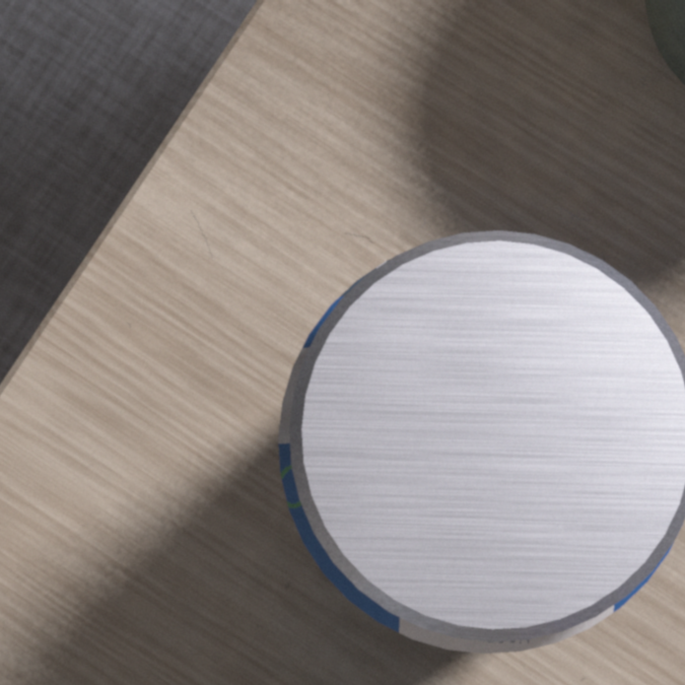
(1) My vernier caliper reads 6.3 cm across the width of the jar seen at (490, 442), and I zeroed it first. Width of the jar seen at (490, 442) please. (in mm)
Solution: 63
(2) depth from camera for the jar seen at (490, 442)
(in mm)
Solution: 258
